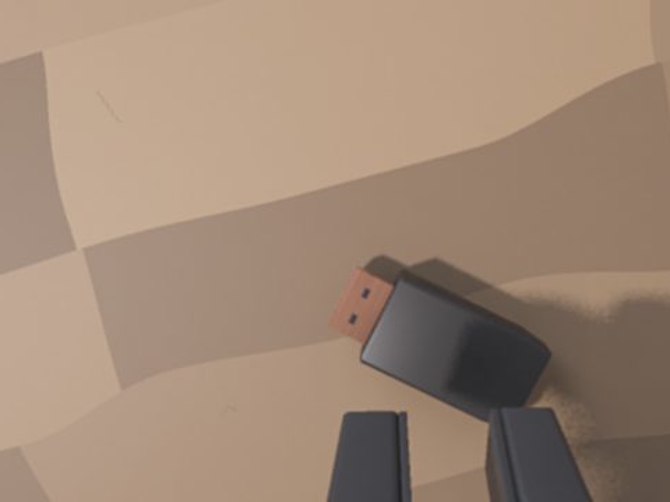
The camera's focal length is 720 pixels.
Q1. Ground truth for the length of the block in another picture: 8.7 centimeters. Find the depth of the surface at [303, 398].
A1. about 16.2 centimeters

